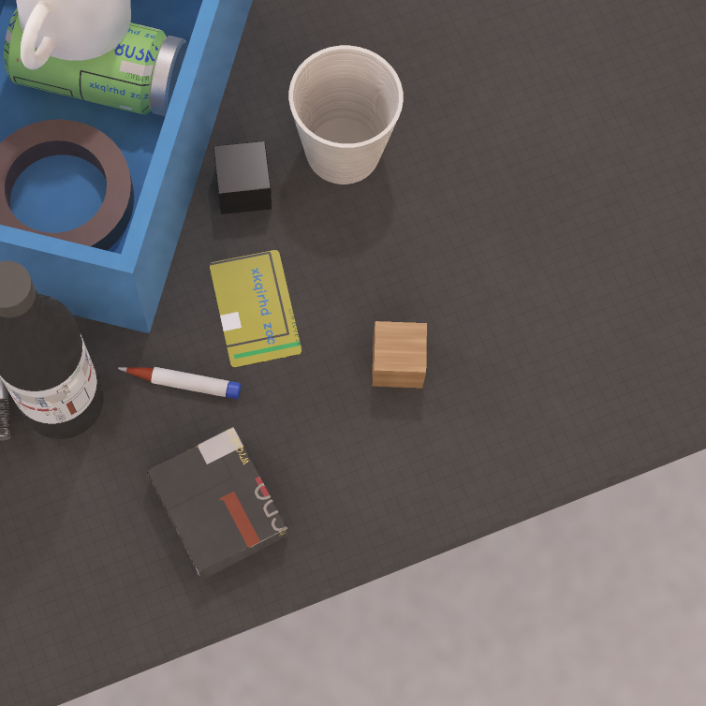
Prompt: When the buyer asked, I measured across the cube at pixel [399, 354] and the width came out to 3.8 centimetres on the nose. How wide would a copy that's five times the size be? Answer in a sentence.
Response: That comes to 19 centimetres.

